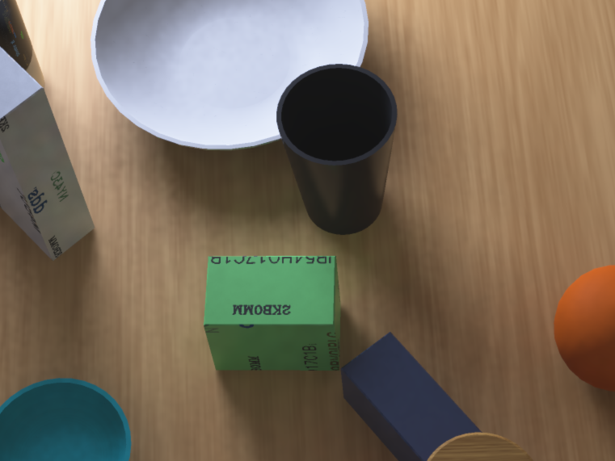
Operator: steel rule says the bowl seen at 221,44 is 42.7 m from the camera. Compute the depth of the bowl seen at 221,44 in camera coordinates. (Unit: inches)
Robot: 42.7 m can't be right. It looks like about 42.7 in.
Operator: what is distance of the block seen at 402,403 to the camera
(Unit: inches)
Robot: 35.5 in.
